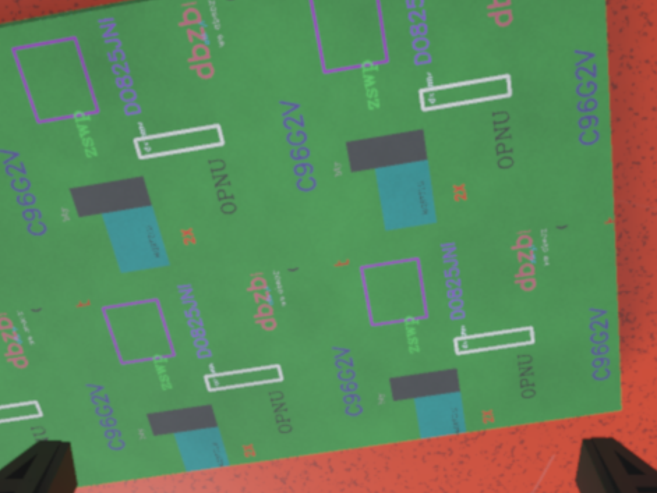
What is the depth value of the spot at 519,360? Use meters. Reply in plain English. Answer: The spot at 519,360 has a depth from the camera of 0.209 m.
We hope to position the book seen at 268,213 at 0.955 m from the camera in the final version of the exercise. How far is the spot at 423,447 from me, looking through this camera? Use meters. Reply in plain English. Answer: In camera coordinates, the spot at 423,447 has a depth of 0.238 m.
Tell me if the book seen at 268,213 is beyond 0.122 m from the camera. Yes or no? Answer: Yes.
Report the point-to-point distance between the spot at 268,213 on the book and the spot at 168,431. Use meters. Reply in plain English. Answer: The direct distance between the spot at 268,213 on the book and the spot at 168,431 works out to 0.074 m.
